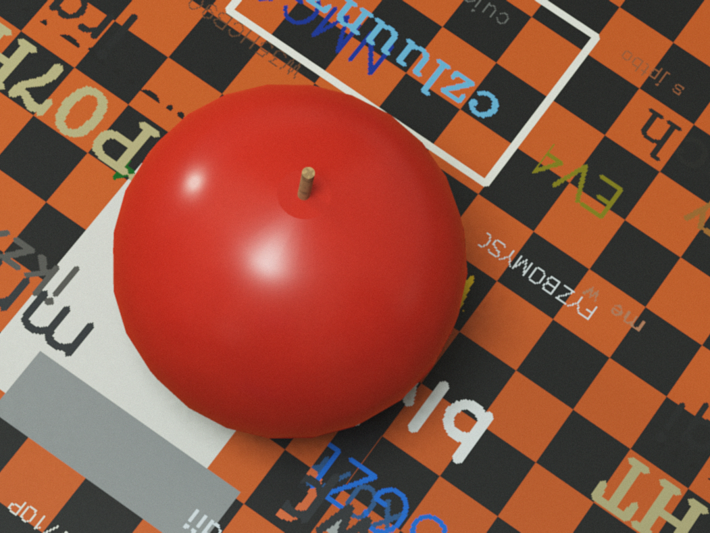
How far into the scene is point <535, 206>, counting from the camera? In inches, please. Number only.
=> 22.6
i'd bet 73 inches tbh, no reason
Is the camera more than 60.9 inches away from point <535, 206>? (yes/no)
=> no
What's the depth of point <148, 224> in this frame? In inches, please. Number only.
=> 19.8
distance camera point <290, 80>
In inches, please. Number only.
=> 22.8
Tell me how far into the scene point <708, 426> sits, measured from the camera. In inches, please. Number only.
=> 21.9
